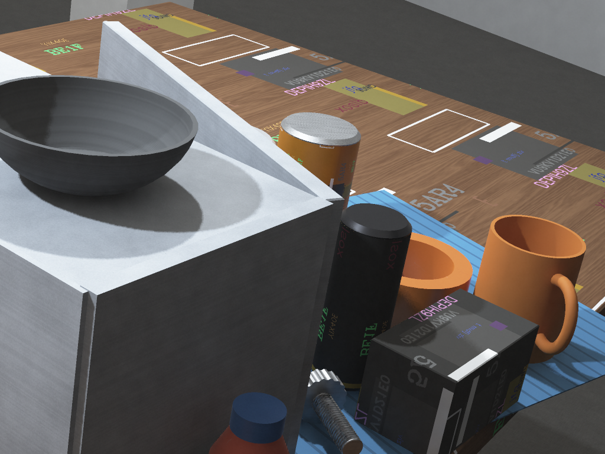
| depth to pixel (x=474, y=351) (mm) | 830 |
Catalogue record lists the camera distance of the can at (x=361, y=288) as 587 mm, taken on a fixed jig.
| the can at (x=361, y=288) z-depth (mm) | 587 |
